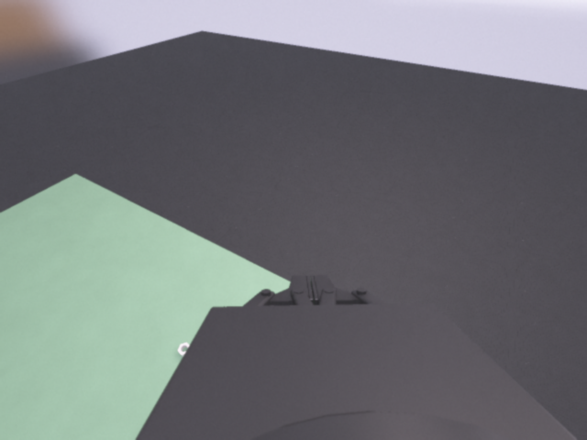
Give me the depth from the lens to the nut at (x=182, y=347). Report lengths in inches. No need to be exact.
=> Approximately 17 inches
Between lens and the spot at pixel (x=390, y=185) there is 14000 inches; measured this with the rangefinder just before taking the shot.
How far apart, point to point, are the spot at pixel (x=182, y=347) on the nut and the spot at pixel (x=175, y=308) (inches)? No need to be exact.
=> Approximately 3 inches
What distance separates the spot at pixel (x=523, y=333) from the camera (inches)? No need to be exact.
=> Approximately 44 inches
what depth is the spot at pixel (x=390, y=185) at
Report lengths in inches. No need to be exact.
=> It looks closer to 72 inches, so I'd double-check that 14000 inches.
